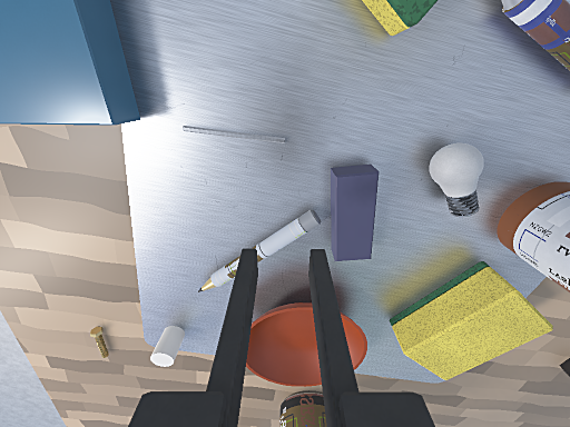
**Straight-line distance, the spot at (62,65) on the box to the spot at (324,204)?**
161 millimetres.

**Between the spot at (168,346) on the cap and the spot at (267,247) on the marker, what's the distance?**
144 millimetres.

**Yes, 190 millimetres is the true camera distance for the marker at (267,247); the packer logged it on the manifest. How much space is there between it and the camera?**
190 millimetres.

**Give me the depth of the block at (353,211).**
167 millimetres.

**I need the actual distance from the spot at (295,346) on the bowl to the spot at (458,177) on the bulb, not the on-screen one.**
229 millimetres.

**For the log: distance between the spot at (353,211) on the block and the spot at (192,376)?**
302 millimetres.

